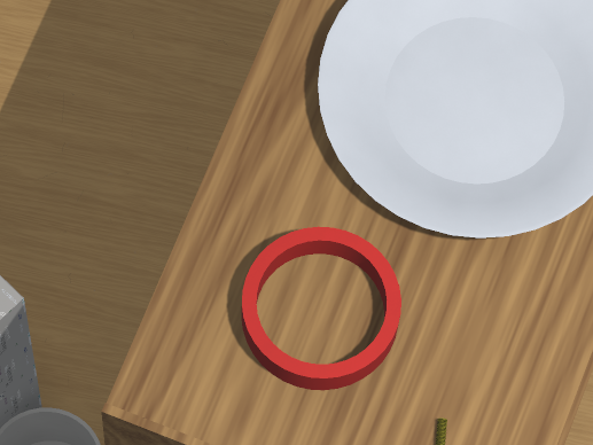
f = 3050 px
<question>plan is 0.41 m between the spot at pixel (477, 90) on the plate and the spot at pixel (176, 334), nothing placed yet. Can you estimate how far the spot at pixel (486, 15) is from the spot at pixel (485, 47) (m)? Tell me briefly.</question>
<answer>Straight line: 0.02 m.</answer>
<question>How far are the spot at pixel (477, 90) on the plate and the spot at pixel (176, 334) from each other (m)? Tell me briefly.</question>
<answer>I'd say 0.24 m.</answer>
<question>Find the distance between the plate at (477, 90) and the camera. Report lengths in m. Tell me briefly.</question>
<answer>I'd say 1.85 m.</answer>
